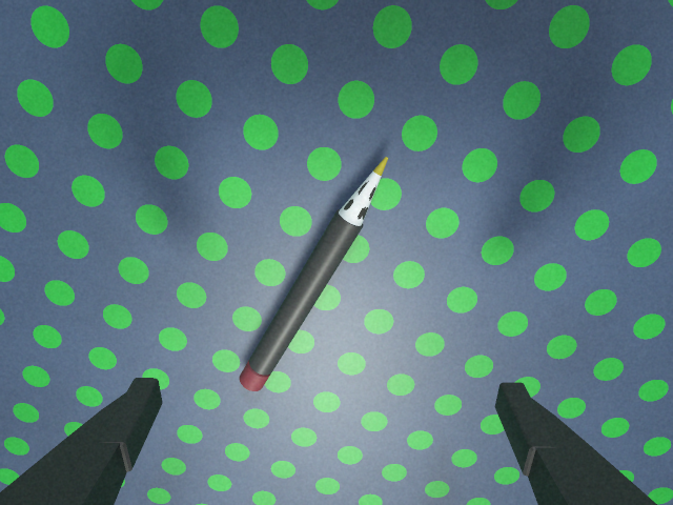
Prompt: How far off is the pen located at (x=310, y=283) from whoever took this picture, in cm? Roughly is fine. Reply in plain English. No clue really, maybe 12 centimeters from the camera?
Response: Looks like 14 centimeters.

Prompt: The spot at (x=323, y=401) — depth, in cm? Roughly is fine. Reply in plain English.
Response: I'd say 17 centimeters.

